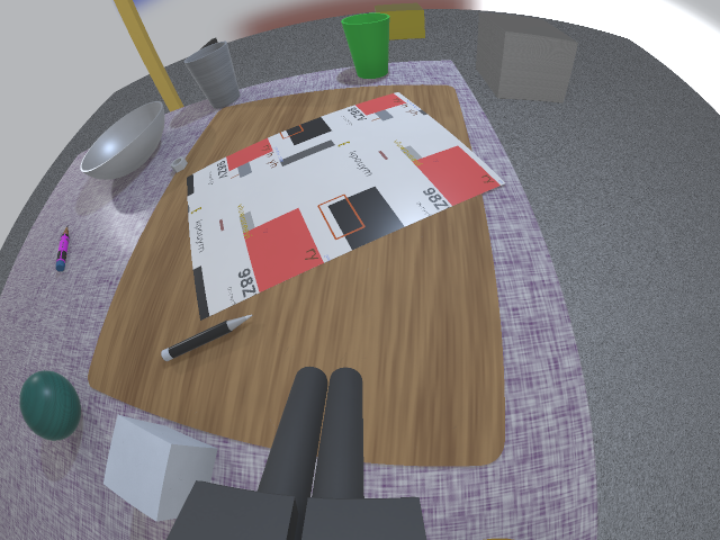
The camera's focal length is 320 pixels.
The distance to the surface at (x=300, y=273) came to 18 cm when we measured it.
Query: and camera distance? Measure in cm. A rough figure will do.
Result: 18
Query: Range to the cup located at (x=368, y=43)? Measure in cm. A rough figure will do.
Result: 26
